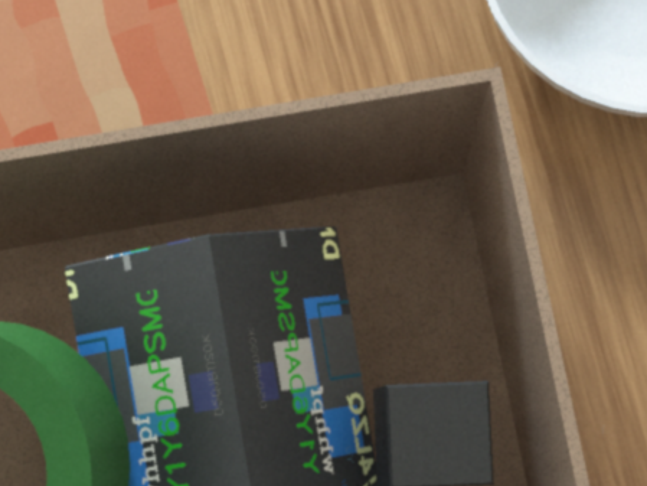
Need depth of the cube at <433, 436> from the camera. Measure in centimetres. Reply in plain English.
Measured from the camera, the cube at <433, 436> is 100.2 centimetres away.
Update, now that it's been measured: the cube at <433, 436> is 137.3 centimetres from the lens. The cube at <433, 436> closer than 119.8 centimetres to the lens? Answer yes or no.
No
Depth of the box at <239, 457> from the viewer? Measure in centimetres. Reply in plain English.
The distance from the camera to the box at <239, 457> is 132.8 centimetres.
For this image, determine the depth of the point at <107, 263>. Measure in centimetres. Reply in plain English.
The point at <107, 263> has a depth from the camera of 137 centimetres.
